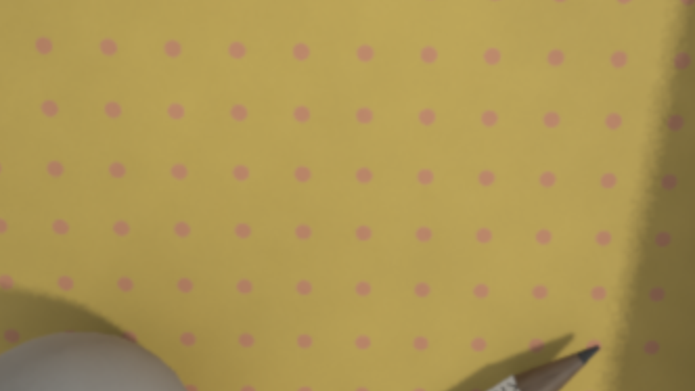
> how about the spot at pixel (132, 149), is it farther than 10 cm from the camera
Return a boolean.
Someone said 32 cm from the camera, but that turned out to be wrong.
True
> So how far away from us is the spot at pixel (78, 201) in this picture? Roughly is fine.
16 cm.
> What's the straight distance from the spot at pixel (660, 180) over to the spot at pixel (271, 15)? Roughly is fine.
7 cm.
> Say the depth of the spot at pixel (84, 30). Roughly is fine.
15 cm.
